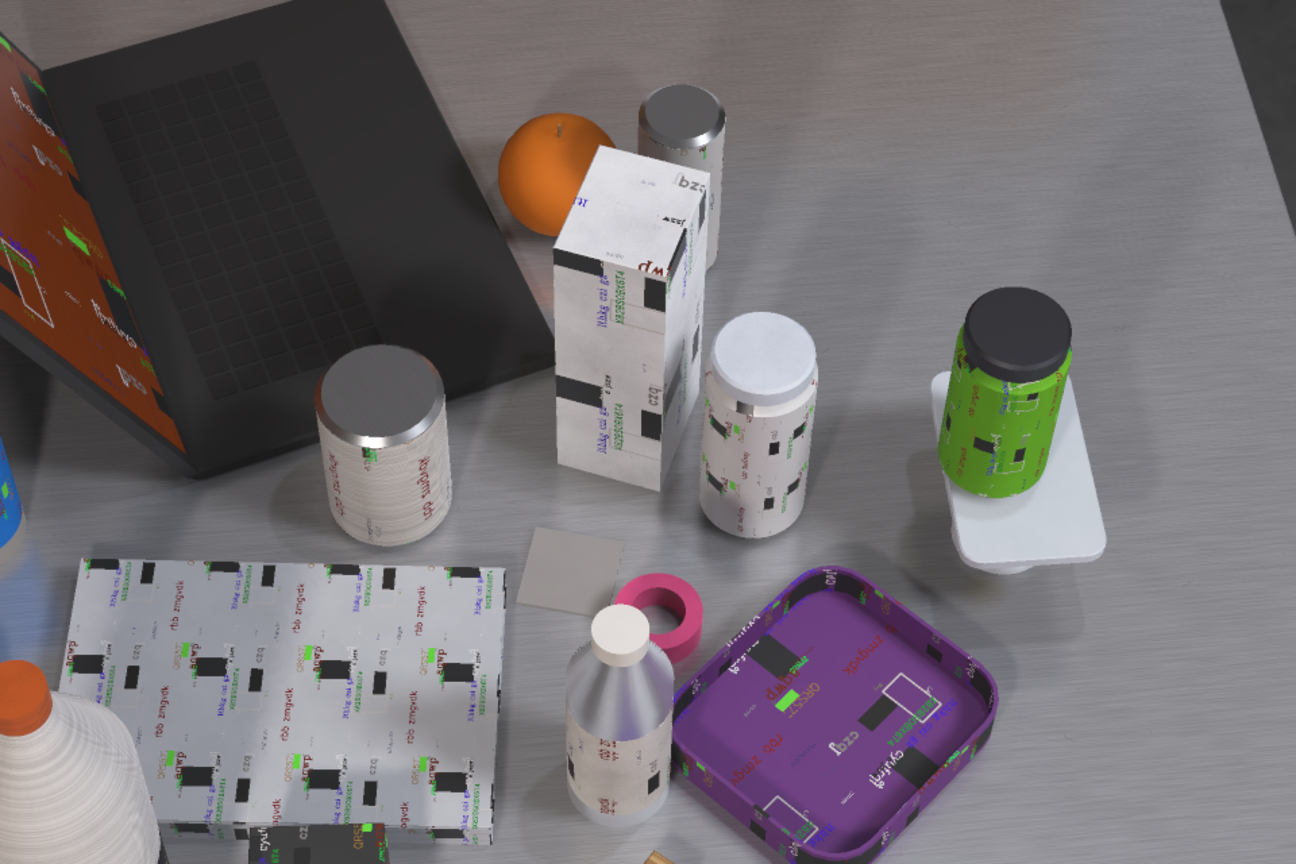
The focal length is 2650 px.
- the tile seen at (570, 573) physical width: 0.05 metres
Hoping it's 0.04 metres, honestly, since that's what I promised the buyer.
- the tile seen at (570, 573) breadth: 0.05 metres
